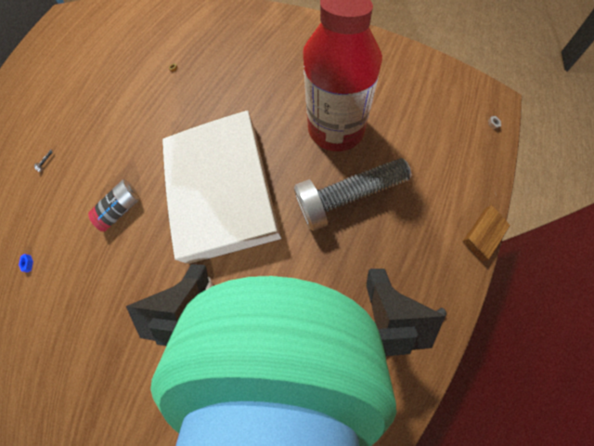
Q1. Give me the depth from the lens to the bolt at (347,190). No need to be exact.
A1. about 22 centimeters

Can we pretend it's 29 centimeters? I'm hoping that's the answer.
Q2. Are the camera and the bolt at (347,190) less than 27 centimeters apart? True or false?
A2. true

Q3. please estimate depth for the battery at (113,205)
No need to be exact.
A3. about 23 centimeters

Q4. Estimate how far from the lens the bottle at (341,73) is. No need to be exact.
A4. about 16 centimeters

